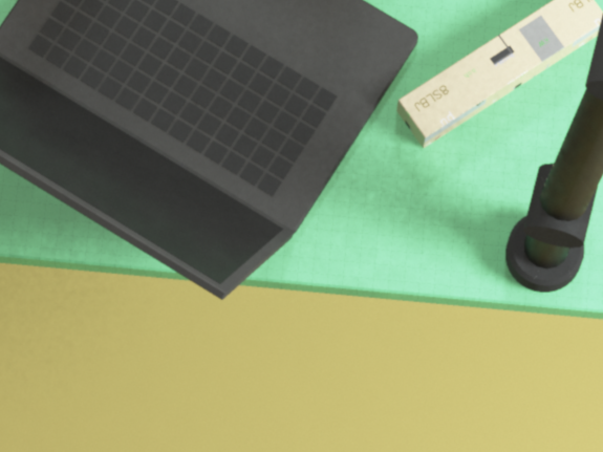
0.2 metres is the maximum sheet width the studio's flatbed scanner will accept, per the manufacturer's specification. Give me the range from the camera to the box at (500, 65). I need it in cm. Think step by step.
Physical size ≈ 4.7 cm
Edges: (487, 43), (516, 87)
Size in the image = √((516 - 487)² + (87 - 43)²) = 53 px
Focal length ≈ 3220 px
Distance = focal length · physical size / size in the image = 3220 · 4.7 / 53 = 285.5 cm
